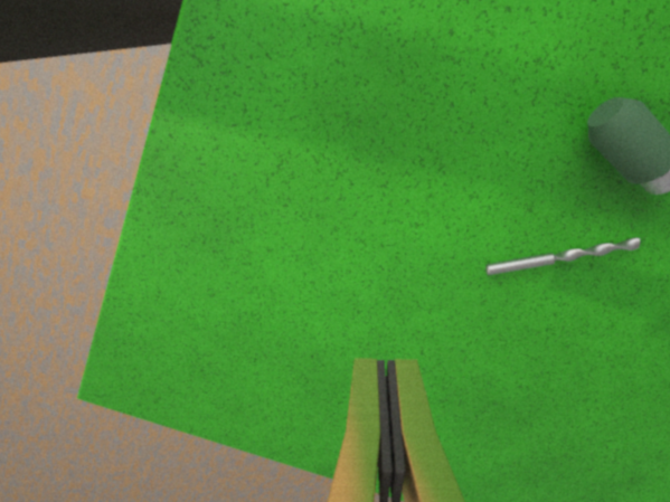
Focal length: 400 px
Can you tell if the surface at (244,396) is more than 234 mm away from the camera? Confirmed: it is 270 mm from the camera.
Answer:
Yep.
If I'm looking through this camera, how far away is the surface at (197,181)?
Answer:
The camera is 197 mm from the surface at (197,181).
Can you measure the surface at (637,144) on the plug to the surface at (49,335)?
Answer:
Straight line: 1589 mm.
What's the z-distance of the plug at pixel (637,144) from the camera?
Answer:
157 mm from the camera.
